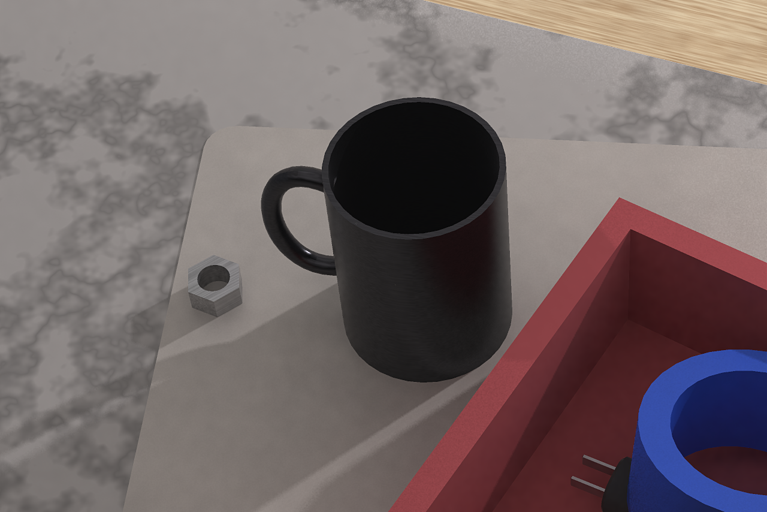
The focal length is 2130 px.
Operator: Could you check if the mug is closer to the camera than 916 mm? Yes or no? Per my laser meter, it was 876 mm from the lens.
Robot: yes
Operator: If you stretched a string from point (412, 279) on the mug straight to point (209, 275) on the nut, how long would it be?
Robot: 134 mm
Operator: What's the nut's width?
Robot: 24 mm
